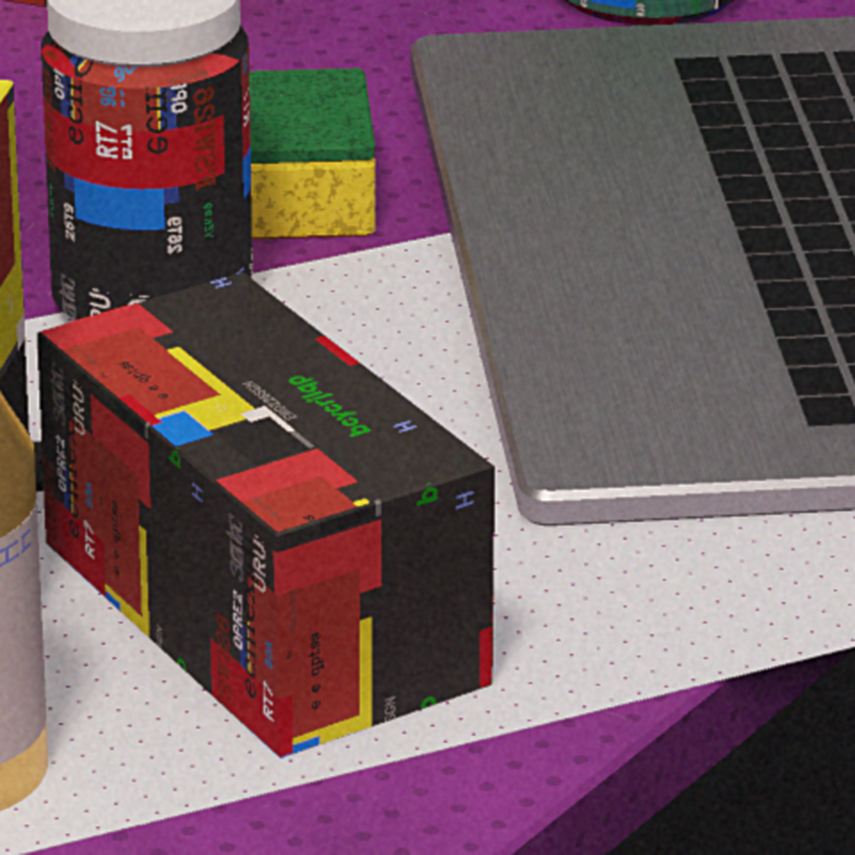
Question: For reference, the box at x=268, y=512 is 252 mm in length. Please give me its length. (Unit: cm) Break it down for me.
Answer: Physical size ≈ 25.2 cm (from the question)
No estimate is needed, so the answer is 25.2 cm.
